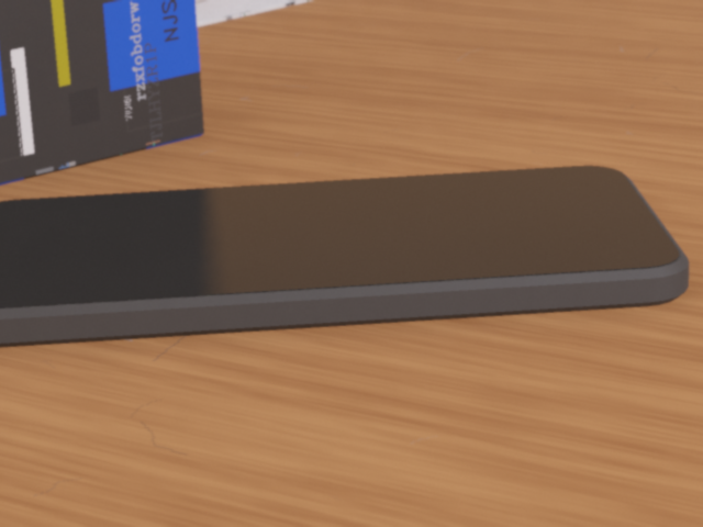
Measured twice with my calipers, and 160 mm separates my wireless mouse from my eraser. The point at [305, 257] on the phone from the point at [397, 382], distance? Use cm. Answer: approx. 5 centimetres
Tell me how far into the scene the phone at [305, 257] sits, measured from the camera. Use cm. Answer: approx. 38.4 centimetres
